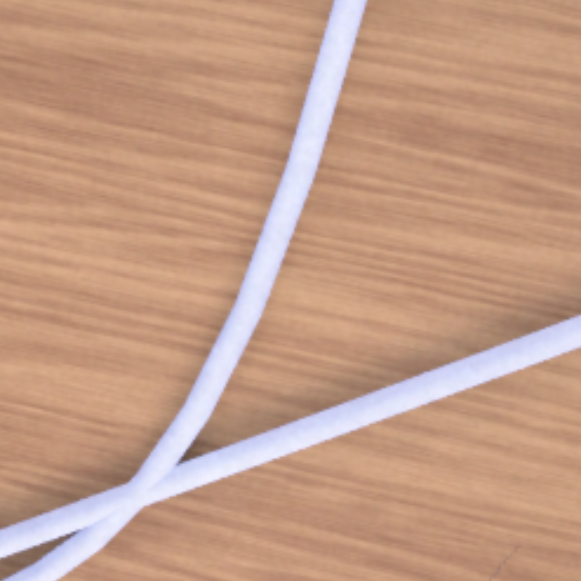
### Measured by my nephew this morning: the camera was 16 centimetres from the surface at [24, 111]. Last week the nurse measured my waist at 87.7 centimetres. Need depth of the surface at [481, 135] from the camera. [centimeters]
15.5

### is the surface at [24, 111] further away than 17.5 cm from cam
no

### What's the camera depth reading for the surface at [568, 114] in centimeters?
15.4

